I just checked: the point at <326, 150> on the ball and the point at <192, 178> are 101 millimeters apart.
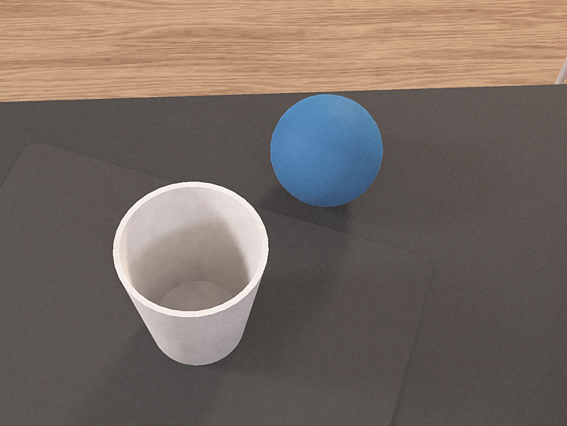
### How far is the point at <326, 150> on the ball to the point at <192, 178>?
101 millimeters

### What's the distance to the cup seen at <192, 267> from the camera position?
around 531 millimeters

